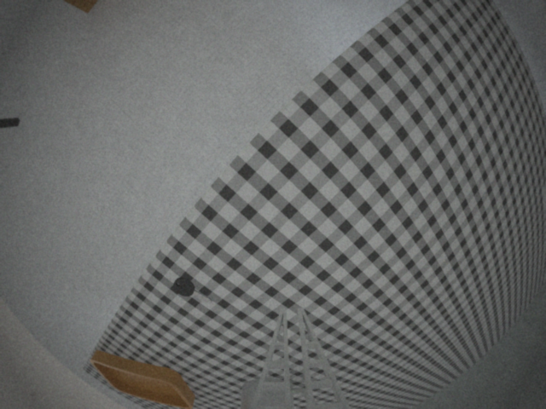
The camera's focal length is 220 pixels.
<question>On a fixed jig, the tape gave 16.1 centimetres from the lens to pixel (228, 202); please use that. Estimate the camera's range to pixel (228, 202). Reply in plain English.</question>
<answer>Based on your figure, 16.1 centimetres.</answer>
